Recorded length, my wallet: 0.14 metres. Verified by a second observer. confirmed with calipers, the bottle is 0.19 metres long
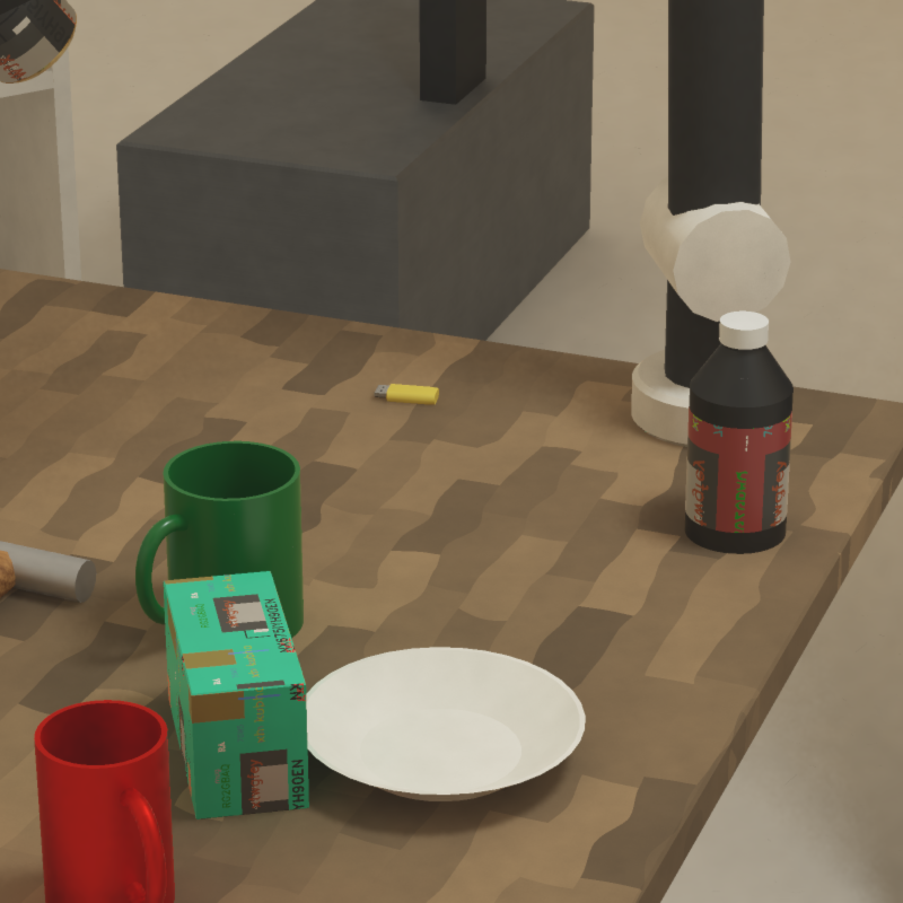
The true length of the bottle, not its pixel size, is 0.19 metres.
